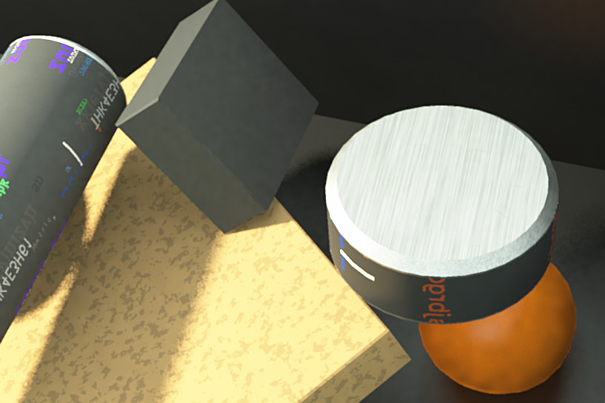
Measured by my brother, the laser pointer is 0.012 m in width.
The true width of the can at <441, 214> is 0.08 m.
